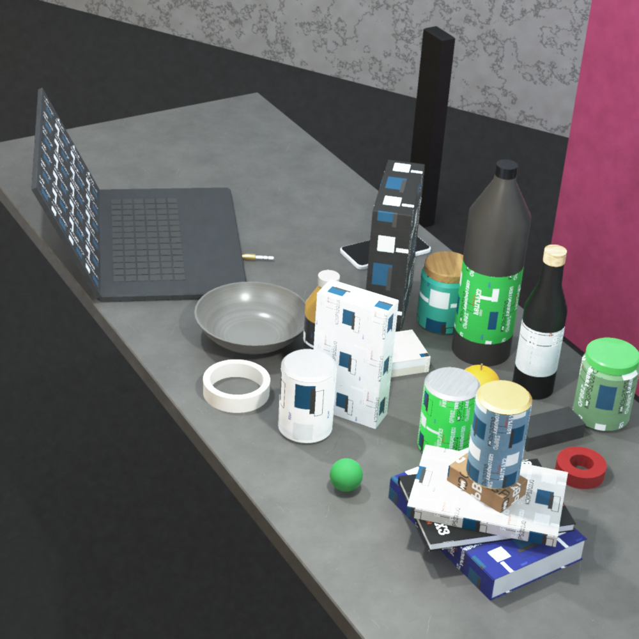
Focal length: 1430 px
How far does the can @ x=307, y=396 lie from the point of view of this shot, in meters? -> 1.89 metres.
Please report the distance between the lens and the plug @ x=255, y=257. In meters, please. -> 2.32 metres.
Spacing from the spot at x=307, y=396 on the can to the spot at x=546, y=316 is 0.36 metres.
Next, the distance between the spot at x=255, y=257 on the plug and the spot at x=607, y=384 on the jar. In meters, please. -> 0.66 metres.
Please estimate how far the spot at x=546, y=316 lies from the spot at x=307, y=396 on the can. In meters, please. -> 0.36 metres.
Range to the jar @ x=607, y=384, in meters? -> 1.97 metres.
